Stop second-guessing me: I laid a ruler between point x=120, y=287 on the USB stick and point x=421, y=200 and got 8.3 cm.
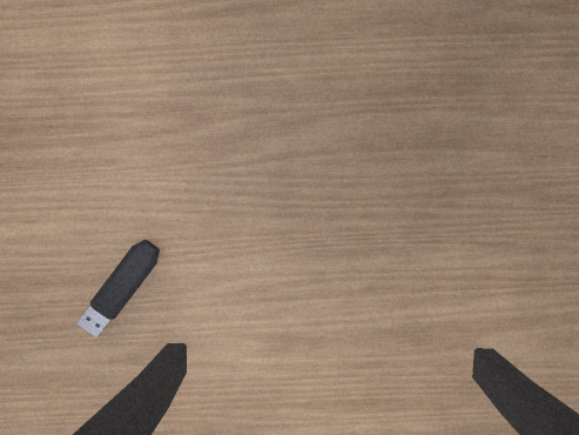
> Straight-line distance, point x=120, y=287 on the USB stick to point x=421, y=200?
8.3 cm
